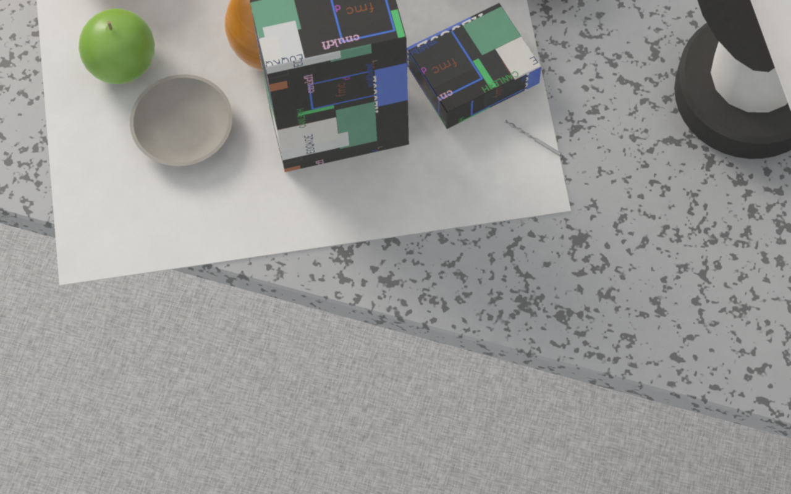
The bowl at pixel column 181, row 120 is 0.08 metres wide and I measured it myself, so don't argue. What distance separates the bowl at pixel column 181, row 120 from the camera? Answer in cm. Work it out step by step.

True size ≈ 8.0 cm, as given
Opposite edges: (130, 120), (232, 120)
Size in pixels = 232 - 130 = 102 px
Focal length ≈ 1720 px
Distance from the camera = focal length × true size / size in pixels = 1720 × 8.0 / 102 = 134.9 cm
